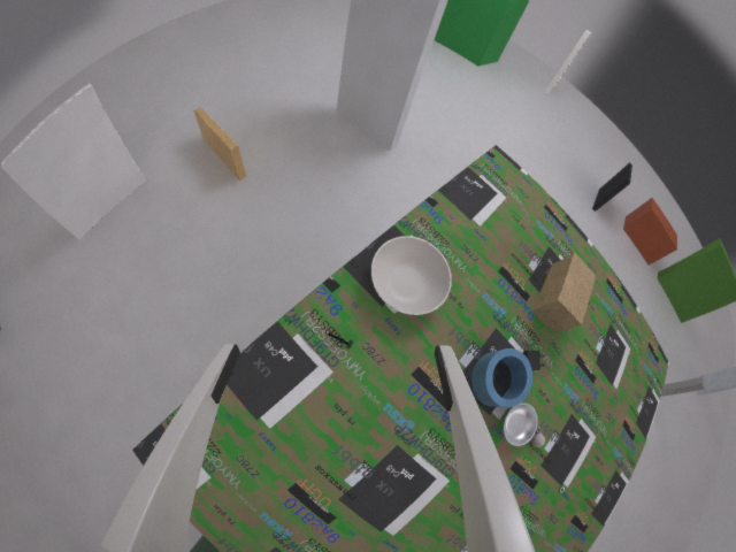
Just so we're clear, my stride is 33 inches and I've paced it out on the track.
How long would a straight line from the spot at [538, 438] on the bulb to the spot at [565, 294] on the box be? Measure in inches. I'd say 11 inches.
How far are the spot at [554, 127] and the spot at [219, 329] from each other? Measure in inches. Estimated: 115.4 inches.
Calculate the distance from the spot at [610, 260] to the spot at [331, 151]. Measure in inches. Roughly 77 inches in a straight line.
